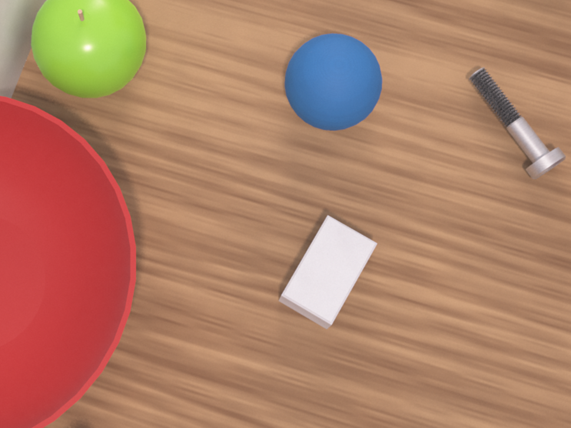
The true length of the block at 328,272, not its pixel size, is 2.2 inches.
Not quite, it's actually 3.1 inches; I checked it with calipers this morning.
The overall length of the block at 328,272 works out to 3.1 inches.
